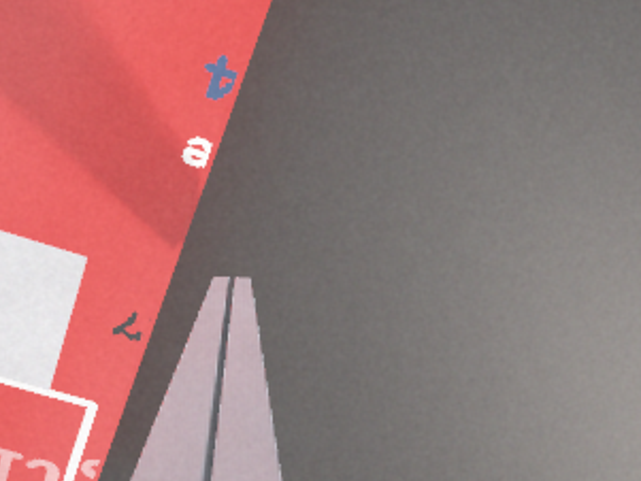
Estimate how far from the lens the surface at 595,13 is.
Roughly 12.7 cm.
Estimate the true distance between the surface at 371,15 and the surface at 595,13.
Roughly 3.5 cm.
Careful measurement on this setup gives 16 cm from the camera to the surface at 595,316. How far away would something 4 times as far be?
64 cm.
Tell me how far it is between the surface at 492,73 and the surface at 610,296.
Roughly 5.3 cm.
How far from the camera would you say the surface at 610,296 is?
Roughly 15.7 cm.
